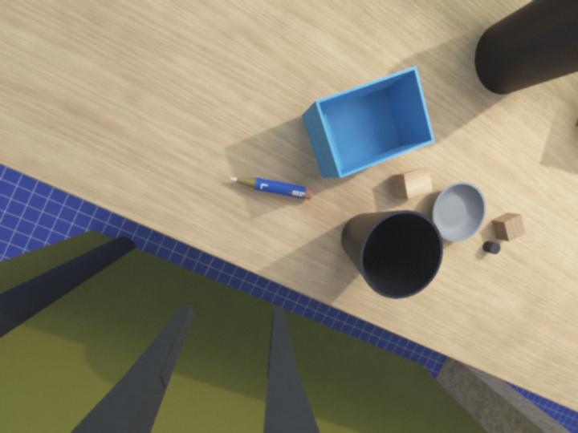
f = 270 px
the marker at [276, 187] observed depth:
312 millimetres
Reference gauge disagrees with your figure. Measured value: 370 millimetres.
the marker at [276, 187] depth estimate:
370 millimetres
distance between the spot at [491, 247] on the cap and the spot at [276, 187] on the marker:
371 millimetres
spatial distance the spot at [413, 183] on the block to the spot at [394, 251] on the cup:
103 millimetres
